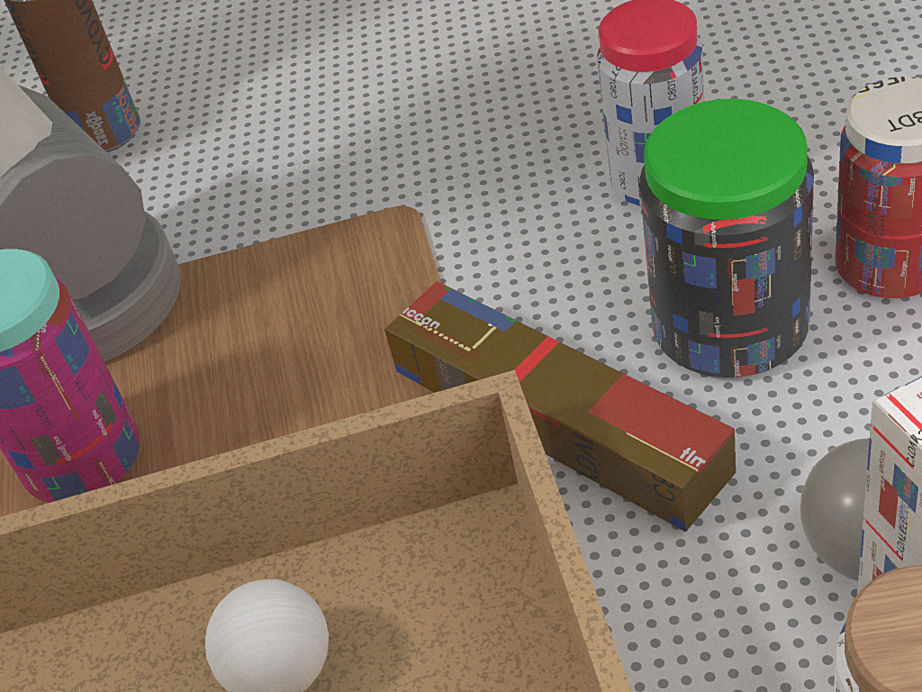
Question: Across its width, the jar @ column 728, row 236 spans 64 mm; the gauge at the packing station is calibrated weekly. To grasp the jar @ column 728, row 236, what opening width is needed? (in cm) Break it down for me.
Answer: Real size ≈ 6.4 cm, as given
There's nothing to calculate: the width is 6.4 cm.
